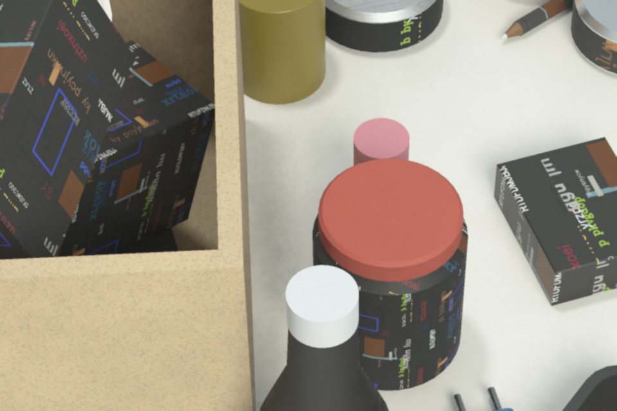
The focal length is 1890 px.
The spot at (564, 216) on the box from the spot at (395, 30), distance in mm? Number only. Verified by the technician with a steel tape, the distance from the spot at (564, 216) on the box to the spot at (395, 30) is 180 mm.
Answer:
180
